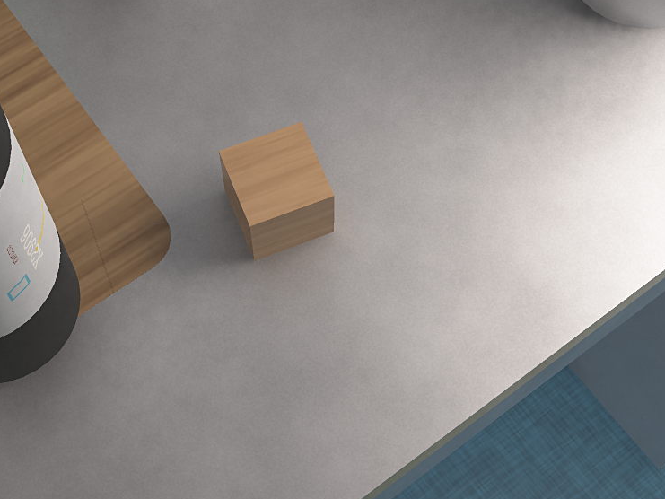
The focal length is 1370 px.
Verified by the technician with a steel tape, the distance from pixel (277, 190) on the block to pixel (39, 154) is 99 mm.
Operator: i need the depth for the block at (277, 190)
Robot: 465 mm
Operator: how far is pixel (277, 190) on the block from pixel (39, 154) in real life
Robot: 99 mm
